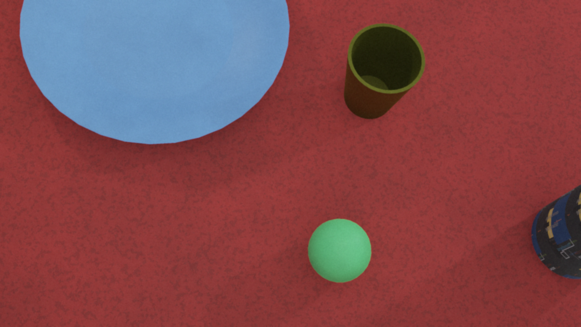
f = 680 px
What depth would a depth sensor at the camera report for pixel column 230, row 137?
Approximately 62.7 centimetres
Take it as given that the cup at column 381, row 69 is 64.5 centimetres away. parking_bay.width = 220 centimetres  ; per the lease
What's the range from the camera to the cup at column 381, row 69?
64.5 centimetres
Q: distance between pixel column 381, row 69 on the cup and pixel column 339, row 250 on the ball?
Approximately 19.2 centimetres
